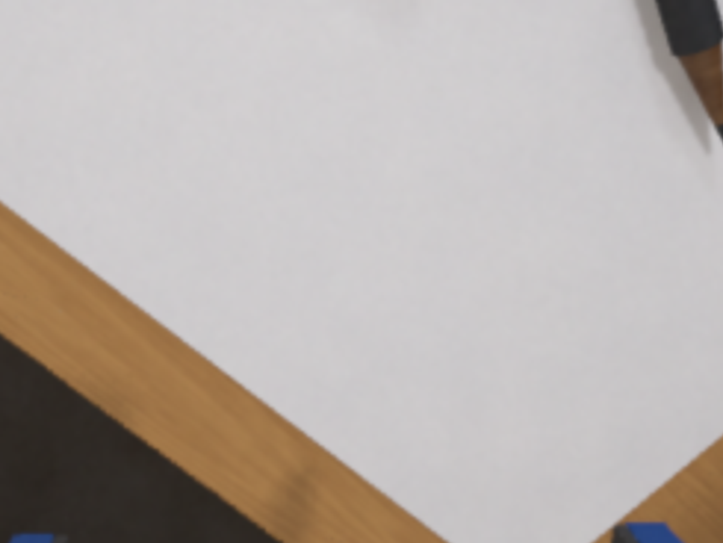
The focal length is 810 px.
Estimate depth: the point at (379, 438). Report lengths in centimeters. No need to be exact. It's about 31 cm away.
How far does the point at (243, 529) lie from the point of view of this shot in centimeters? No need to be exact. It's about 74 cm away.
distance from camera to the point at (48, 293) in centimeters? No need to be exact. About 28 cm.
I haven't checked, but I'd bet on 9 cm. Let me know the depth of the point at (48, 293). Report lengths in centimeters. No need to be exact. Depth: 28 cm.
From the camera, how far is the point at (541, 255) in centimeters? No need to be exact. Around 29 cm.
